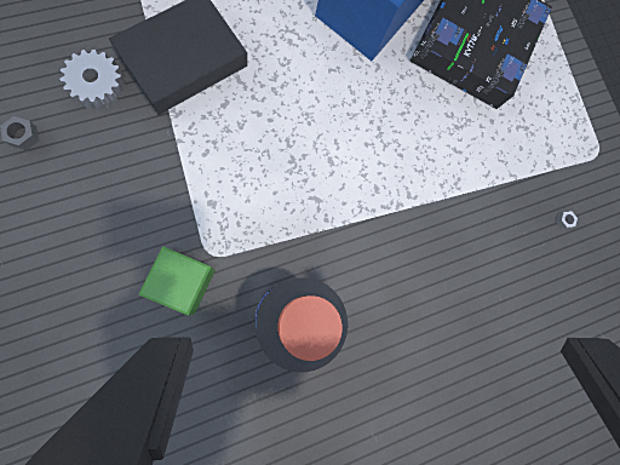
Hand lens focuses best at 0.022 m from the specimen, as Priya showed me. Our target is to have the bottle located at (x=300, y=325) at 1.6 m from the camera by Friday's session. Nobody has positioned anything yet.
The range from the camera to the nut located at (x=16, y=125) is 0.3 m.
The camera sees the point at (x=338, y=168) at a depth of 0.33 m.
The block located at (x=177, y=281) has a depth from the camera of 0.27 m.
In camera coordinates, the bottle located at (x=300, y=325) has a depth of 0.2 m.
